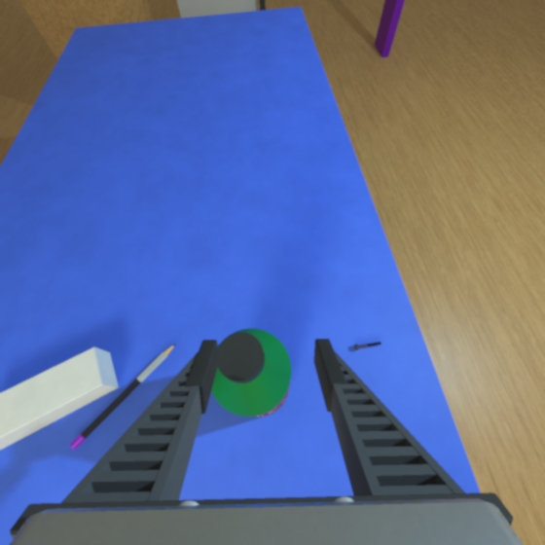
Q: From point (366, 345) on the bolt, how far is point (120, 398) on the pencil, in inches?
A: roughly 11.9 inches
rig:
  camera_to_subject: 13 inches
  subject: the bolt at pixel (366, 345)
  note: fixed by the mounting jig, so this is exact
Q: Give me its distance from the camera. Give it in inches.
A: It's 13 inches, as stated.
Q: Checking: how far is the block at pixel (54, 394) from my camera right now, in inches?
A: Depth: 11.5 inches.
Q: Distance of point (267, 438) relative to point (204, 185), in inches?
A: 15.7 inches
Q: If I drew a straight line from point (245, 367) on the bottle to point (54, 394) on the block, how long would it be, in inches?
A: It comes to 10.4 inches.
